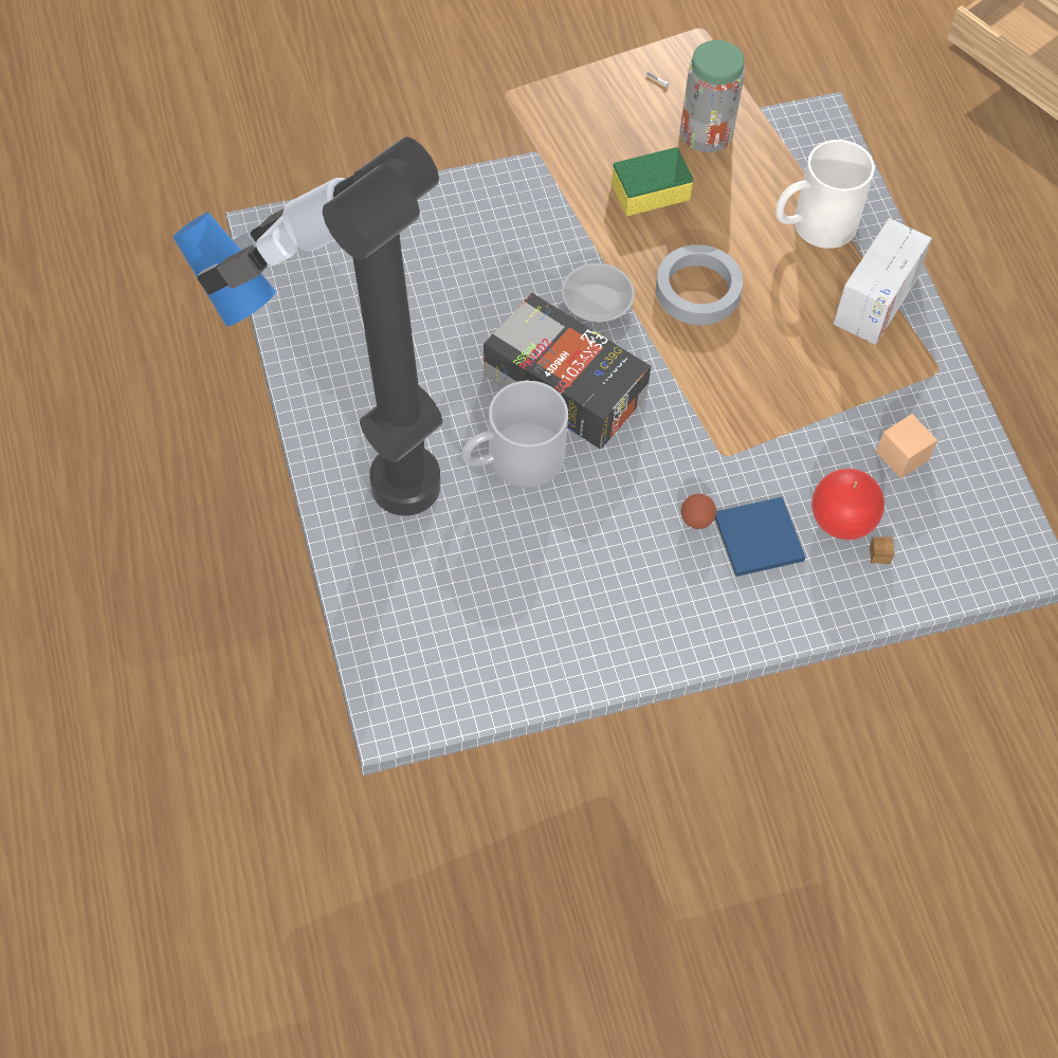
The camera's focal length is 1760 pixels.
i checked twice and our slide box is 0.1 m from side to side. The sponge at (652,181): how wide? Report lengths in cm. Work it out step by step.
Distance ≈ 218.8 cm
Edges: (615, 190), (689, 172)
Apparent span = √((689 − 615)² + (190 − 172)²) = 76 px
True span = distance × apparent span ÷ focal length = 218.8 × 76 ÷ 1760 = 9.4 cm
